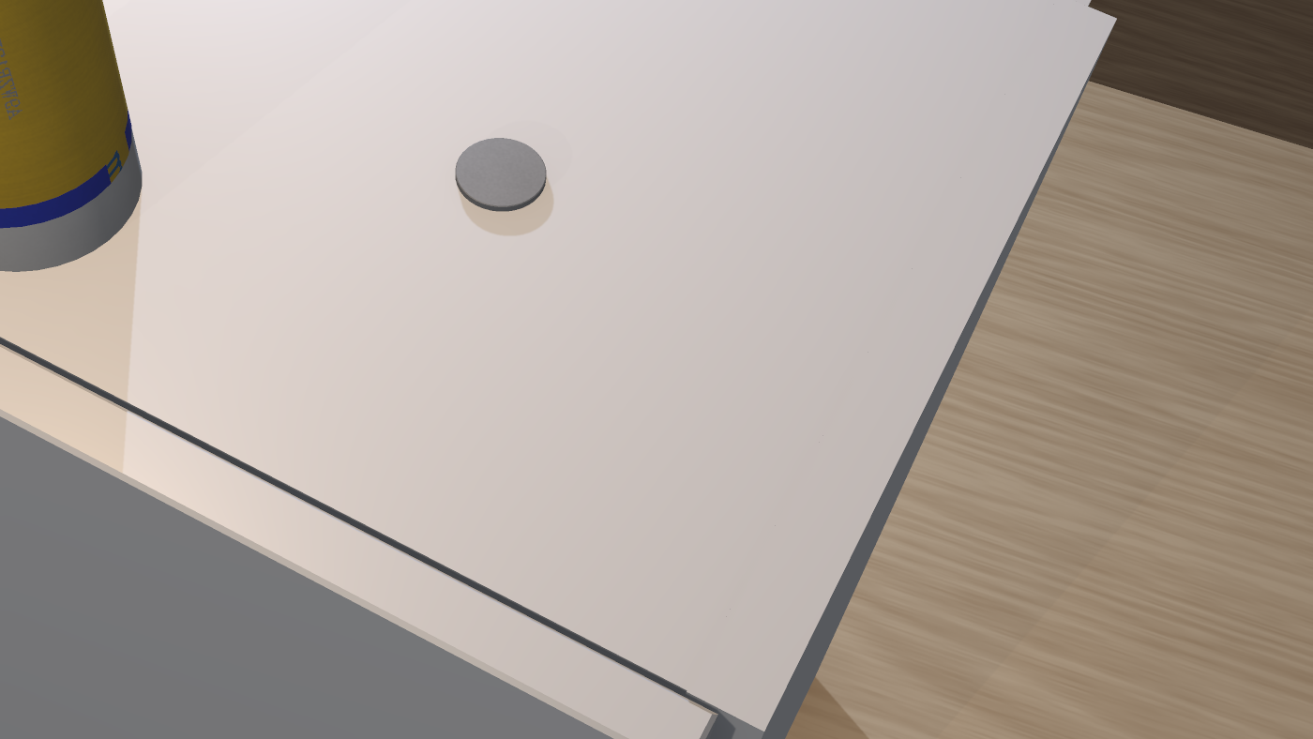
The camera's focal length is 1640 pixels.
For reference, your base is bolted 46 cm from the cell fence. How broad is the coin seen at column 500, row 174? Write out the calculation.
Distance ~ 37.8 cm
Edge pixels: (456, 174), (546, 174)
Apparent size = 546 - 456 = 90 px
True size = distance * apparent size / focal length = 37.8 * 90 / 1640 = 2.1 cm
